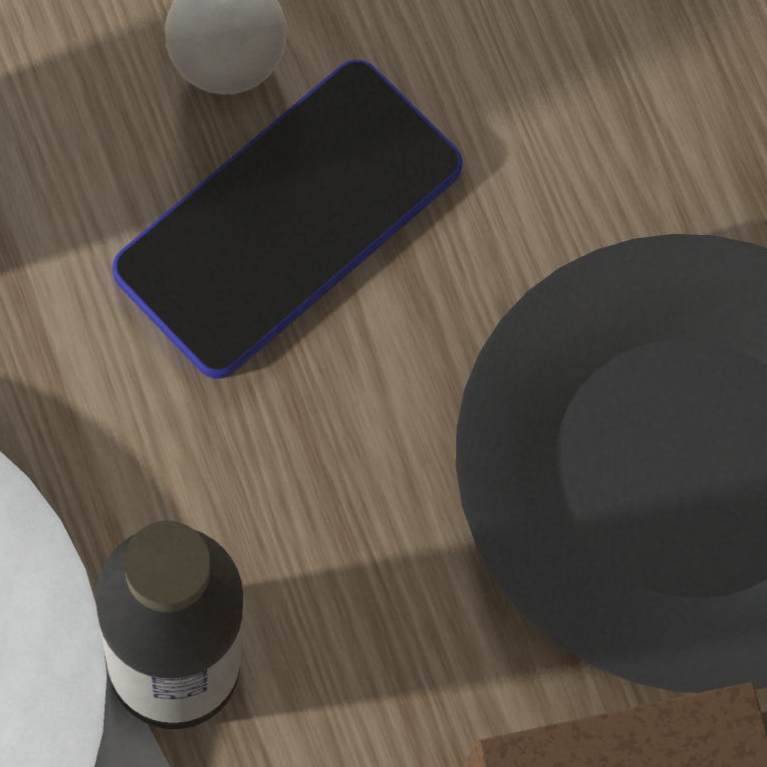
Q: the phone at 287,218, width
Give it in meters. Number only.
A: 0.074
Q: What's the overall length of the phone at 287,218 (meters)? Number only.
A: 0.151
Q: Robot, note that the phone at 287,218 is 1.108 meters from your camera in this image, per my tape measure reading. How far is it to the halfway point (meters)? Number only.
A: 0.554
